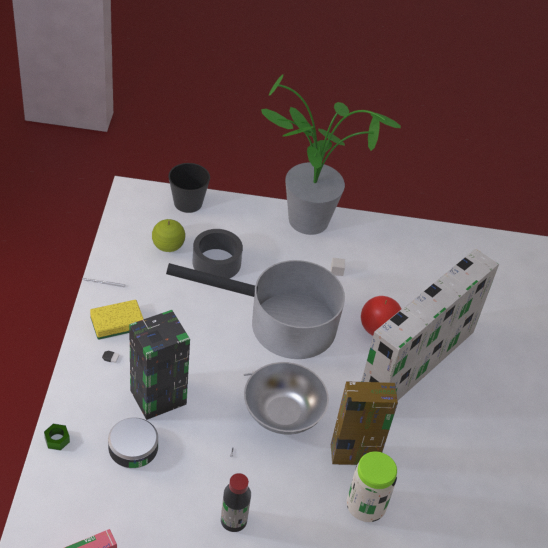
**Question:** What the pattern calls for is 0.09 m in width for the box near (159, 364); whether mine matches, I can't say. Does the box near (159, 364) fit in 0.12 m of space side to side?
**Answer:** Yes

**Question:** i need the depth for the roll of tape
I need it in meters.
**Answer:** 2.08 m

